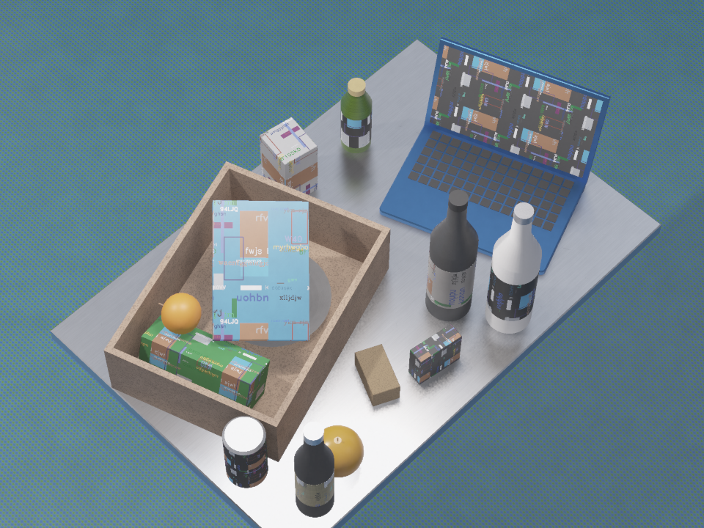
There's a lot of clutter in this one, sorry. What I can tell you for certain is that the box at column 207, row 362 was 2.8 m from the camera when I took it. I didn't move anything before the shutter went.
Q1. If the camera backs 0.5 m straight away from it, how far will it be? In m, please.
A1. 3.3

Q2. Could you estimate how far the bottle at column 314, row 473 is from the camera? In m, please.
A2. 2.6

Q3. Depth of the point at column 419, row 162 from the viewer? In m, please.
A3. 3.1

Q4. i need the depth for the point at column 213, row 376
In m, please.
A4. 2.8

